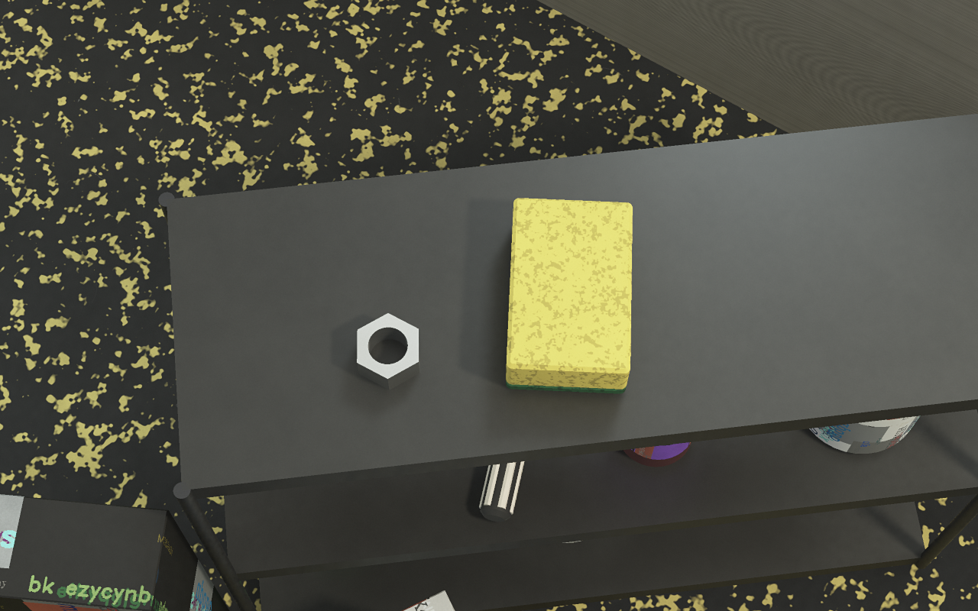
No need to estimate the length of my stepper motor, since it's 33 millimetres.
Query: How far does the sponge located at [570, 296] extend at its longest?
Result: Maybe 102 millimetres.
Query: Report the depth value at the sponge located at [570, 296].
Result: 879 millimetres, roughly.
